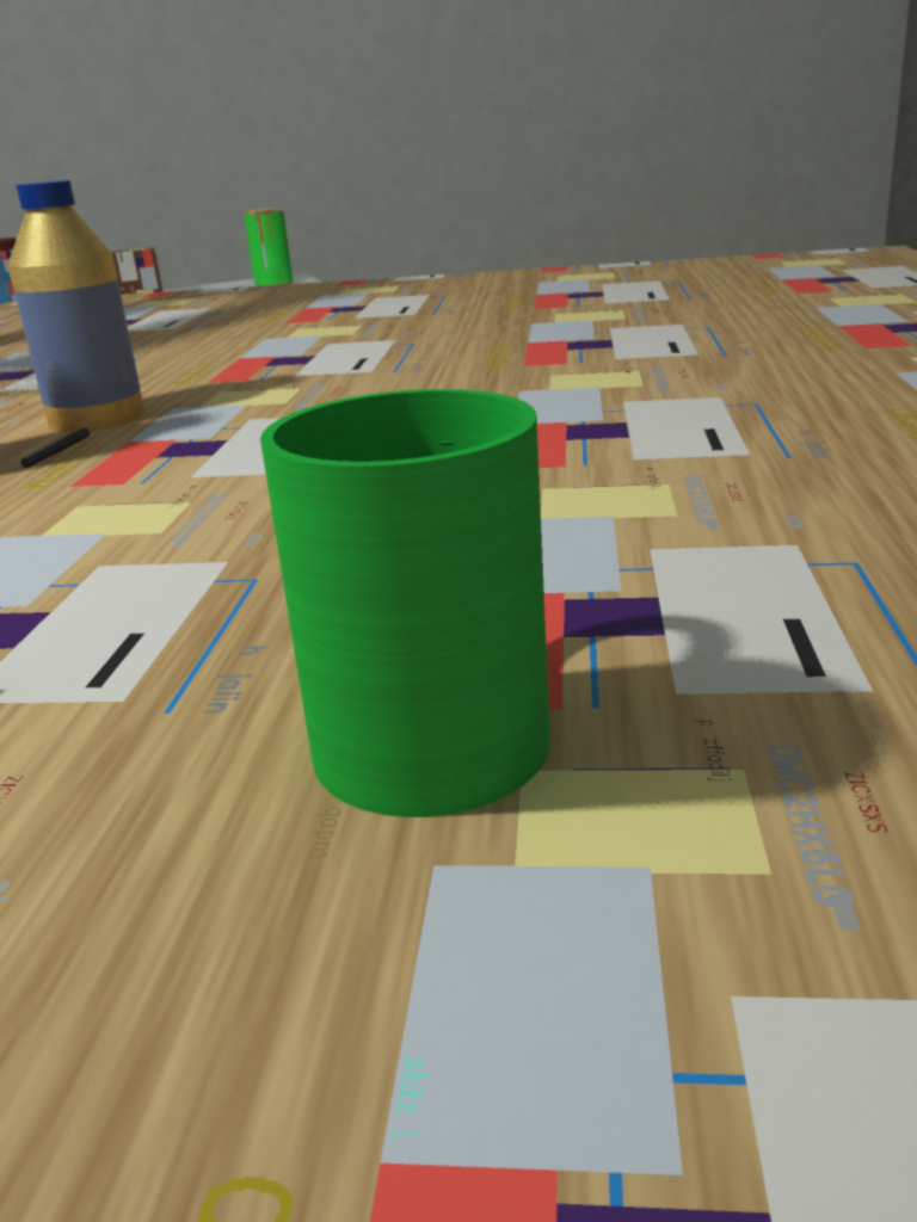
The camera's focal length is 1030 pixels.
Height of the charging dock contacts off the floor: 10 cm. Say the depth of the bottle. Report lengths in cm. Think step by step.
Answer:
Actual span ≈ 14.0 cm
Edge pixels: (40, 183), (102, 428)
Span in pixels = √((102 - 40)² + (428 - 183)²) = 253 px
Distance = focal length × actual span / span in pixels = 1030 × 14.0 / 253 = 57.0 cm
